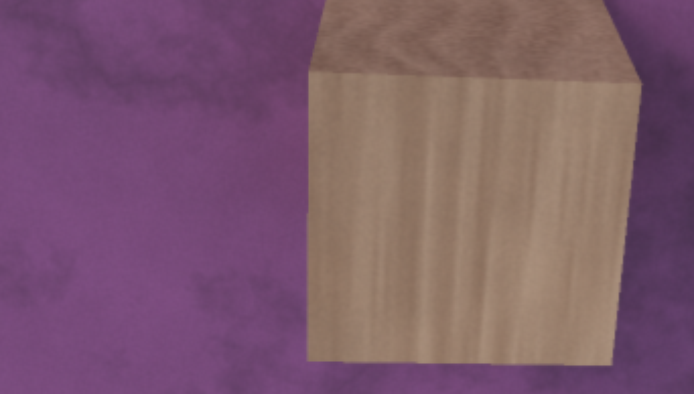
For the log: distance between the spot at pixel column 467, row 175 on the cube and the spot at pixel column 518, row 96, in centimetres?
1.4
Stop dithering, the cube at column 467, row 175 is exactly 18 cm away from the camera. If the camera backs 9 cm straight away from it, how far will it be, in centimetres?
27
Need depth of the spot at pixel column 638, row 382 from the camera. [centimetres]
24.9
